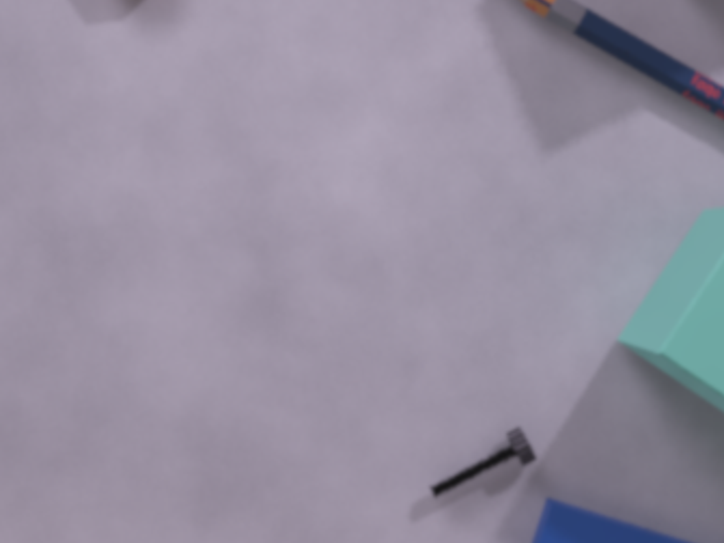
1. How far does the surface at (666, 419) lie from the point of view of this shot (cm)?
38 centimetres
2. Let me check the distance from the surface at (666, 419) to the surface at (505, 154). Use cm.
10.2 centimetres
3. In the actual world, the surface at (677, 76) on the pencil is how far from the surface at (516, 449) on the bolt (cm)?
12.9 centimetres
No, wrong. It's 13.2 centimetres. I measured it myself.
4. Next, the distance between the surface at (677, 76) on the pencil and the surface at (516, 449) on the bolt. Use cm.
13.2 centimetres
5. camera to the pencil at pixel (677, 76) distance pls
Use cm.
37.8 centimetres
